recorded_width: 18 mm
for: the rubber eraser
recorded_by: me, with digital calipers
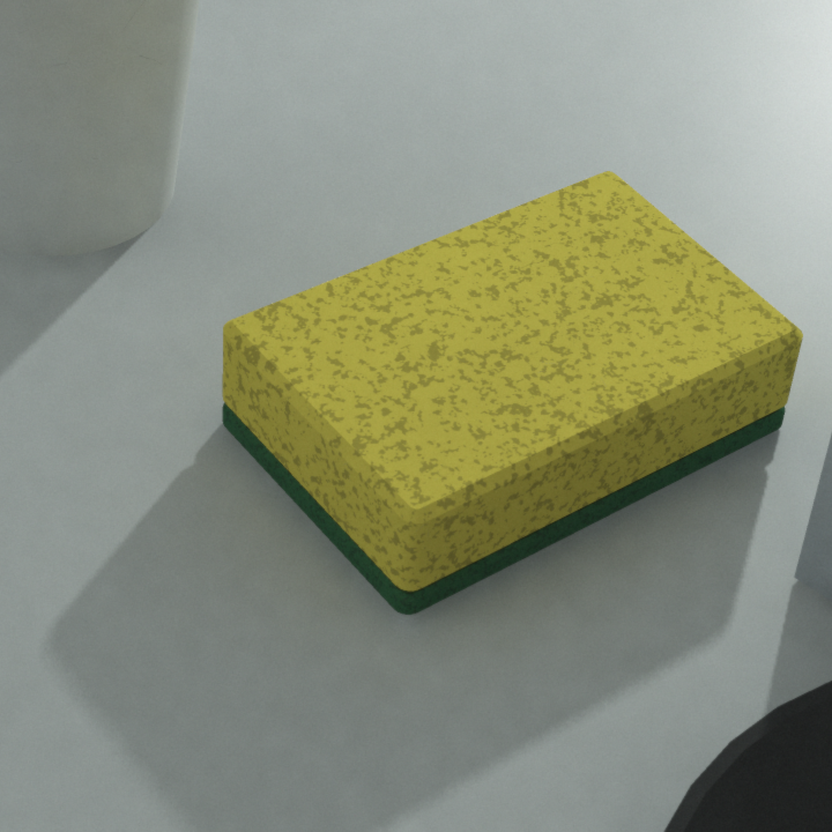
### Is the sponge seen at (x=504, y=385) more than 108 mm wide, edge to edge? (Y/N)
N

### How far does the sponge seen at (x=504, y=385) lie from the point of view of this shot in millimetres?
452 mm

